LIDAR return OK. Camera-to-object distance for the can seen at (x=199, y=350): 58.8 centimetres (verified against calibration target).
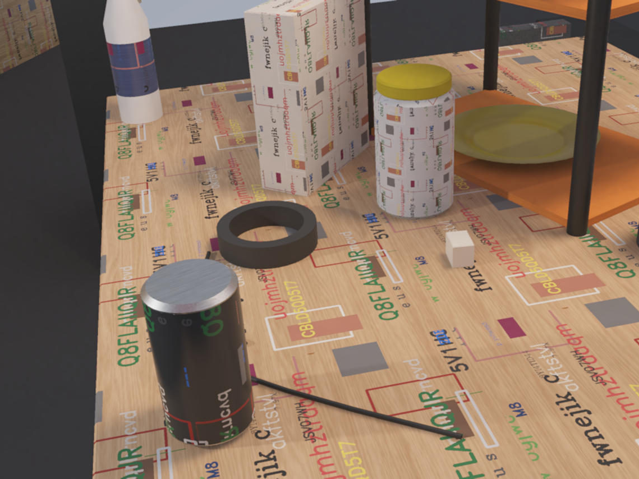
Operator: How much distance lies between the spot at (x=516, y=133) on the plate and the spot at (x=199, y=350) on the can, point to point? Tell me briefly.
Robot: Straight line: 65.6 centimetres.
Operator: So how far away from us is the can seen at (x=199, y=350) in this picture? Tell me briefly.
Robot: That's 58.8 centimetres.
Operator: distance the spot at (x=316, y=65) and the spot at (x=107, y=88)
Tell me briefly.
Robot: I get 161.6 centimetres.
